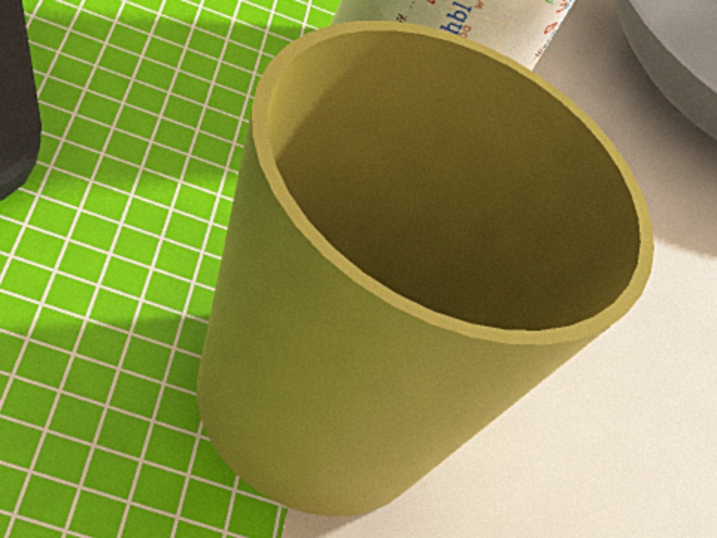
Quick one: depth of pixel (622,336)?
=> Pixel (622,336) sits 35.4 cm from the camera.
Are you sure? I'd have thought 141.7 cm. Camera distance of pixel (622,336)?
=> Pixel (622,336) sits 35.4 cm from the camera.
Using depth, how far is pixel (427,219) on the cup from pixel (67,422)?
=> The direct distance between pixel (427,219) on the cup and pixel (67,422) works out to 9.4 cm.
